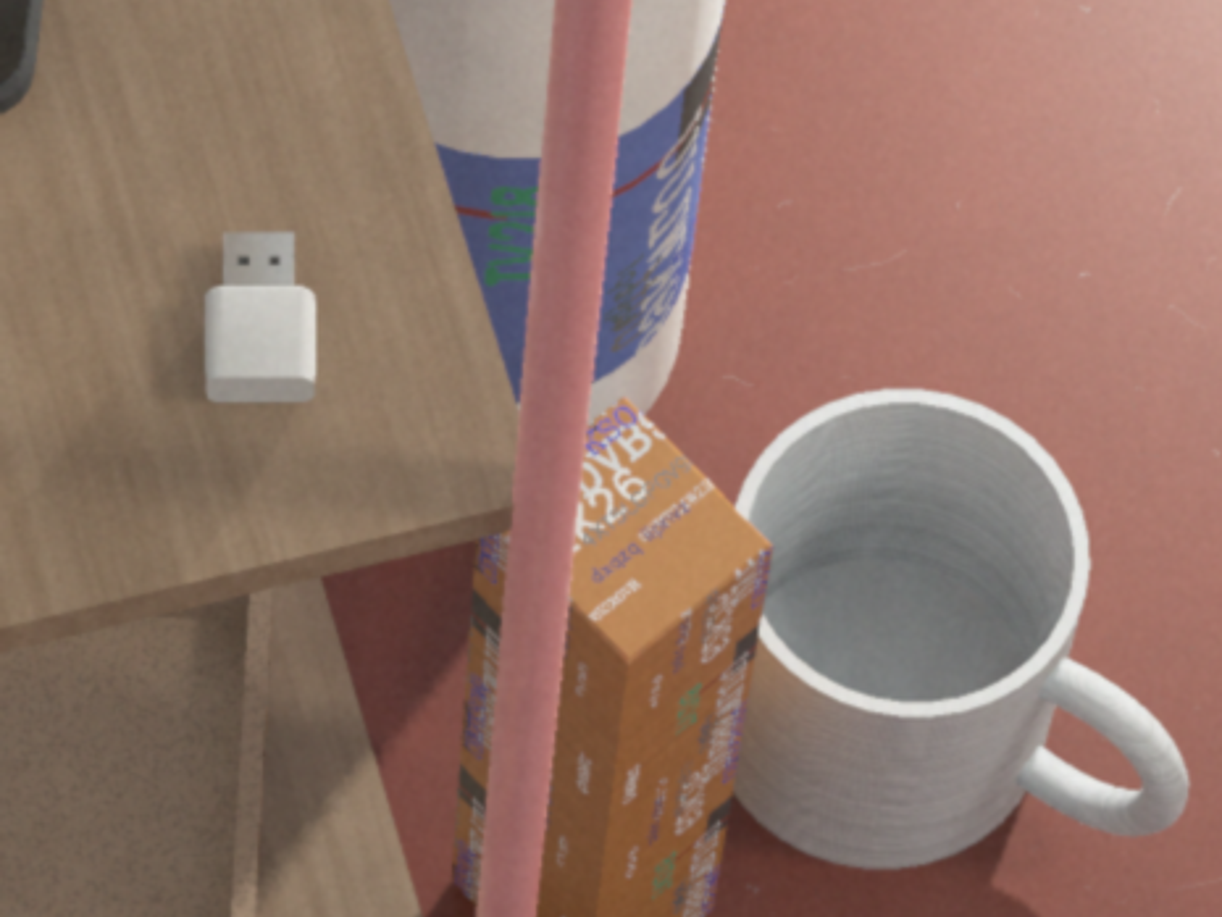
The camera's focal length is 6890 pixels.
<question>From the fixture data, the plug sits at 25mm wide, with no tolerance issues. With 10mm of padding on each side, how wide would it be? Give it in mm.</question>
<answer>45mm.</answer>
